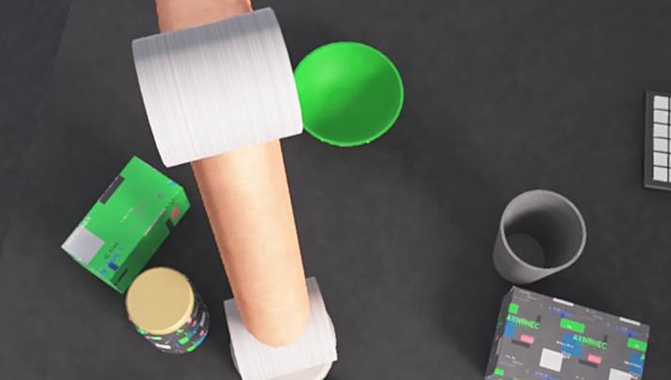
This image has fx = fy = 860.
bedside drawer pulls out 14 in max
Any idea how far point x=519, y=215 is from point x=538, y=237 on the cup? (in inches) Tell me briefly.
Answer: I'd say 2.2 in.
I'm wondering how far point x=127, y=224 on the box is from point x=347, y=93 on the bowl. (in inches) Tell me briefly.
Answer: roughly 12.7 in
